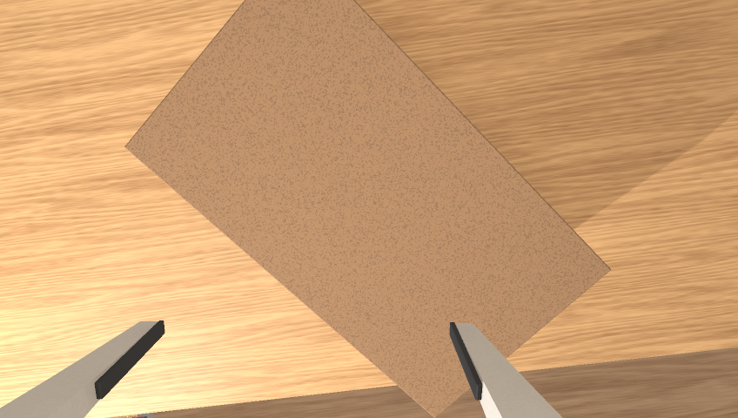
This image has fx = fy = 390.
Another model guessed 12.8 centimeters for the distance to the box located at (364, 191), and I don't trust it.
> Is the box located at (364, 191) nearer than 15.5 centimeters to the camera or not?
no
